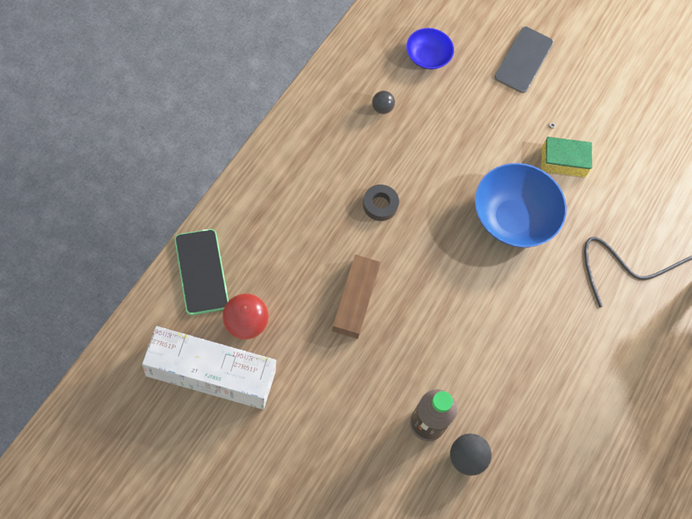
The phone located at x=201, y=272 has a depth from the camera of 1.71 m.
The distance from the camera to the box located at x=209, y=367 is 1.59 m.
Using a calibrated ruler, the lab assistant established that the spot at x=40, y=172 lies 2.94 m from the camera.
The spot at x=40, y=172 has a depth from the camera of 2.94 m.
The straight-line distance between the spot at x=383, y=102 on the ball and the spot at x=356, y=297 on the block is 0.41 m.
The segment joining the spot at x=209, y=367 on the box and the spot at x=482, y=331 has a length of 0.51 m.
